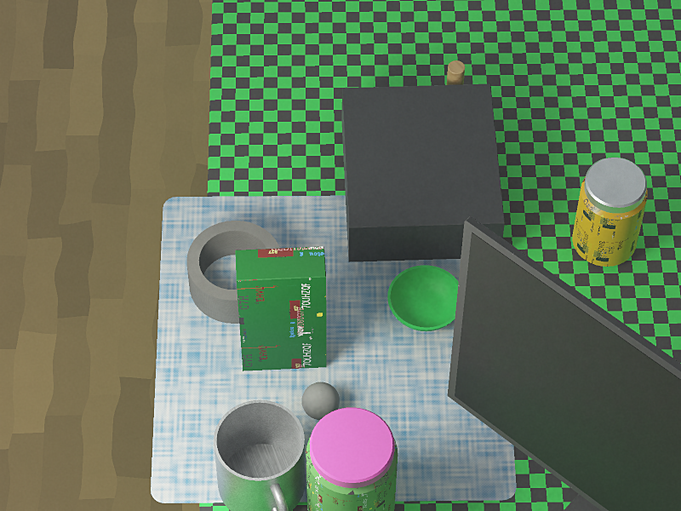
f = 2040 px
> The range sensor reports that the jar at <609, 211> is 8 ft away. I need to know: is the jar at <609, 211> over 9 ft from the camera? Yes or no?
no
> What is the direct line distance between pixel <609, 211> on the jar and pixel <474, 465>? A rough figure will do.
1 ft
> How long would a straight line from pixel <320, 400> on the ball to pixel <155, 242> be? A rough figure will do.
Straight line: 4 ft.
